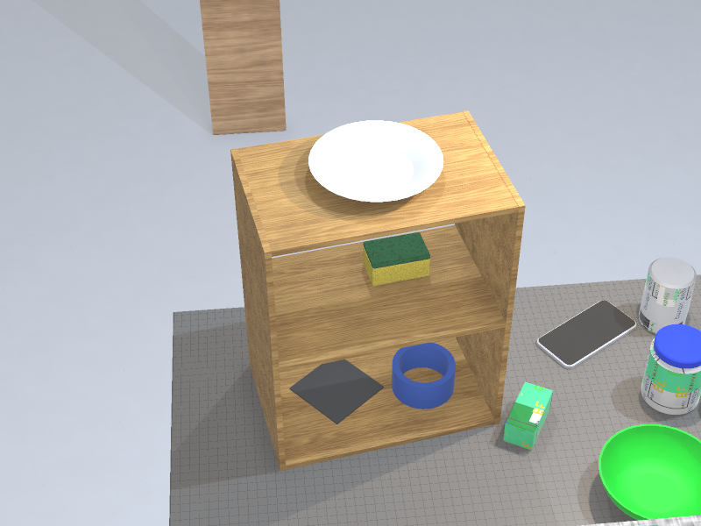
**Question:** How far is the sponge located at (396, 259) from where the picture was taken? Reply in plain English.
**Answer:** Measured from the camera, the sponge located at (396, 259) is 1.7m away.

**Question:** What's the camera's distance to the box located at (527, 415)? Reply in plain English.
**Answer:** The camera depth at the box located at (527, 415) is 1.8m.

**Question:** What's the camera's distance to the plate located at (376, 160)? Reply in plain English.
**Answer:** The plate located at (376, 160) has a depth from the camera of 1.6m.

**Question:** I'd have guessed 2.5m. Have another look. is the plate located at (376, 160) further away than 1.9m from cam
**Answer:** No.

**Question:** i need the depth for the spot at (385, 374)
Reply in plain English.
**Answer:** Seen from the camera, the spot at (385, 374) lies at a depth of 1.9m.

